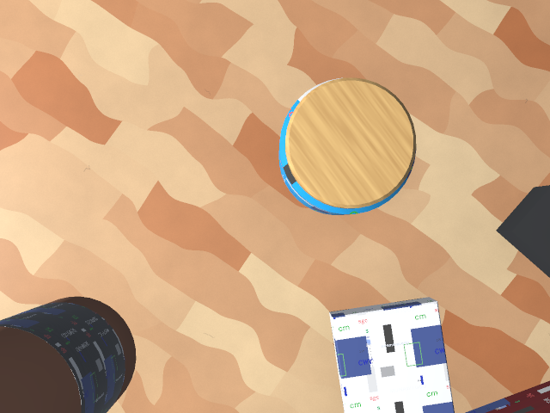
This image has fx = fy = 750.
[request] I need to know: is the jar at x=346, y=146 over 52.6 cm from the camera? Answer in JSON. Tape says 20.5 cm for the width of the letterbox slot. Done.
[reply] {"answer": false}
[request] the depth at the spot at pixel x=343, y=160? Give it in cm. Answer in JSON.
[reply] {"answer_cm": 44.2}
